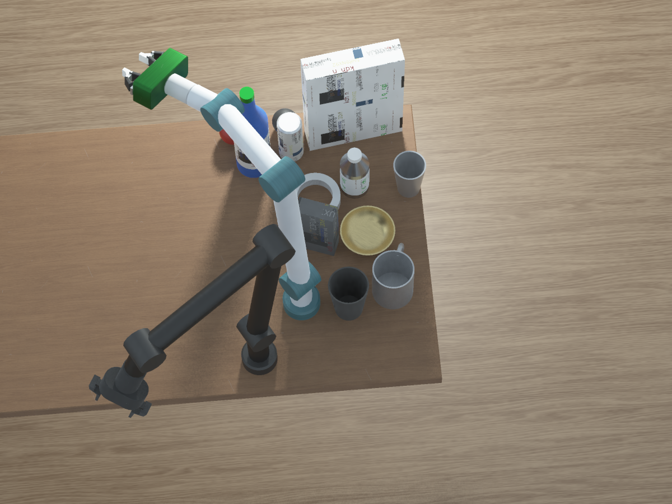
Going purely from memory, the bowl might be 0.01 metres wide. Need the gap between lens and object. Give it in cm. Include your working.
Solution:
Actual size ≈ 11.6 cm
Edge pixels: (340, 230), (395, 230)
Apparent size = 395 - 340 = 55 px
Focal length ≈ 1920 px
Depth = focal length * actual size / apparent size = 1920 * 11.6 / 55 = 404.9 cm
